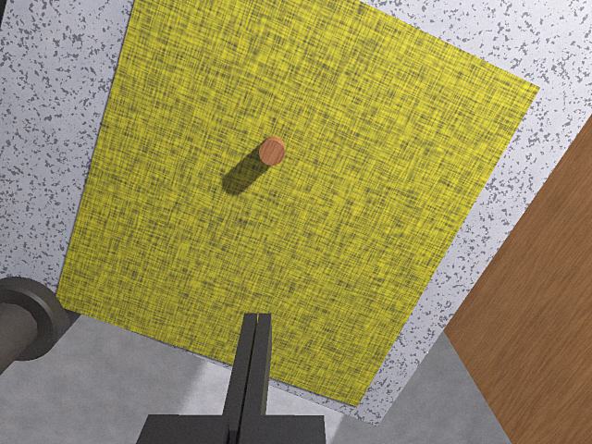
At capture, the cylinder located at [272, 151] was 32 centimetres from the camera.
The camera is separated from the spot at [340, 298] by 38.4 centimetres.
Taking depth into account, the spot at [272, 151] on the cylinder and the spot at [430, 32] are 14.7 centimetres apart.
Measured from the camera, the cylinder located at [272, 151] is 32 centimetres away.
